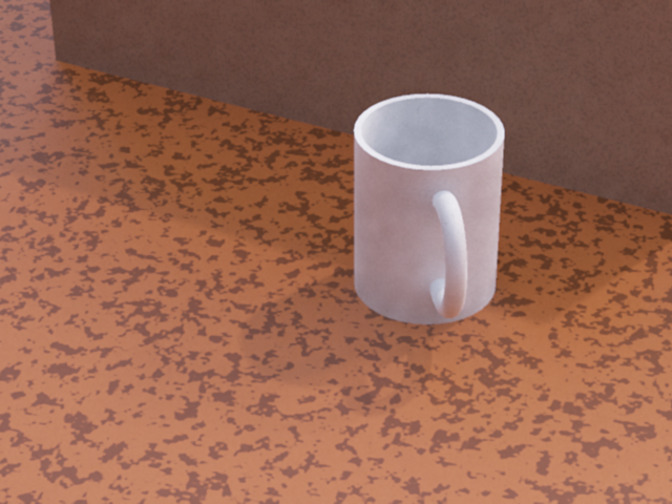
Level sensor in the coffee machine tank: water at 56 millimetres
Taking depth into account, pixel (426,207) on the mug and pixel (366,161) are 35 millimetres apart.
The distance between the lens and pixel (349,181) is 939 millimetres.
